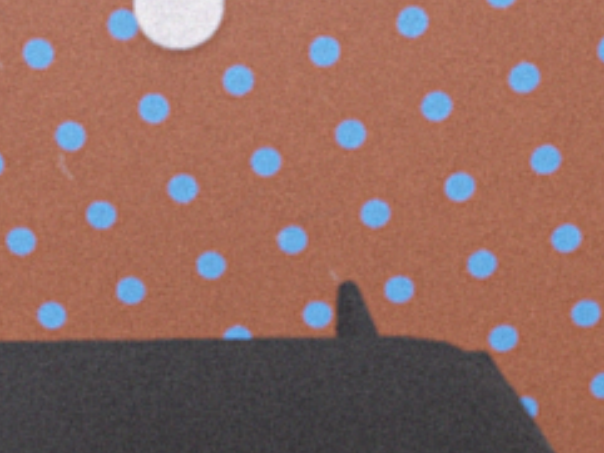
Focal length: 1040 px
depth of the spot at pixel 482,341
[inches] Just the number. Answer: 11.7
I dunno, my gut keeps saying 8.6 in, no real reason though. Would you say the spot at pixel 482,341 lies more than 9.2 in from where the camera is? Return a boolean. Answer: true
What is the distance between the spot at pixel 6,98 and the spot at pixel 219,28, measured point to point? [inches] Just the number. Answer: 2.3
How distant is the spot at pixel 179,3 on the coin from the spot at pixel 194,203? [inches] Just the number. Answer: 2.1
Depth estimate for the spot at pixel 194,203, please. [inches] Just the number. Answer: 10.9
